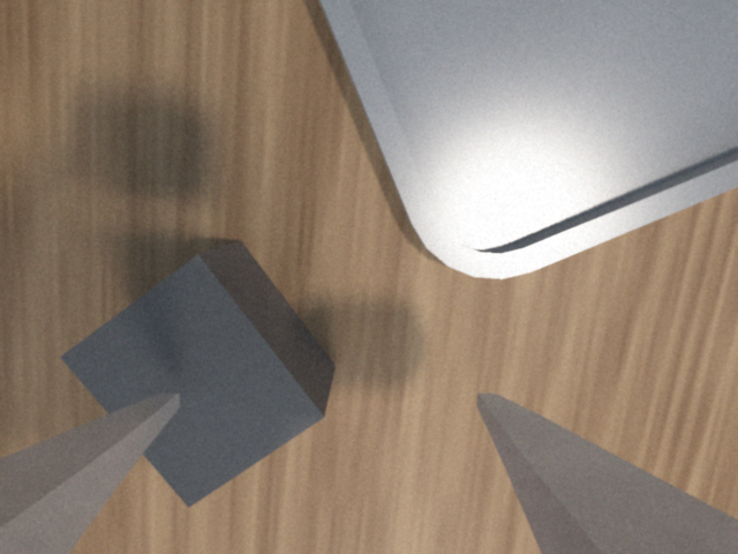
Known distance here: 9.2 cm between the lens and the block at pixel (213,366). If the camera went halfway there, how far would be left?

4.6 cm

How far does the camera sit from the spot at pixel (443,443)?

about 12.6 cm

